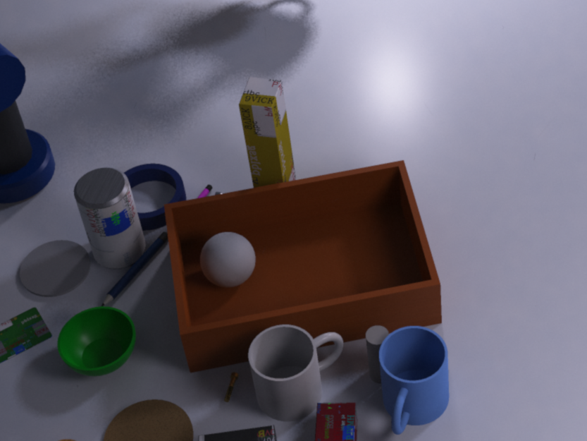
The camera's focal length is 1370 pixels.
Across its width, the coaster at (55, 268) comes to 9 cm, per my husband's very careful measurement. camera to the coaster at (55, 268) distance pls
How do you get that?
Actual size: about 9.0 cm (from the question)
Edge pixels: (21, 279), (89, 257)
Apparent size = sqrt((89 - 21)^2 + (279 - 257)^2) = 71 px
Depth = focal length * actual size / apparent size = 1370 * 9.0 / 71 = 173.7 cm
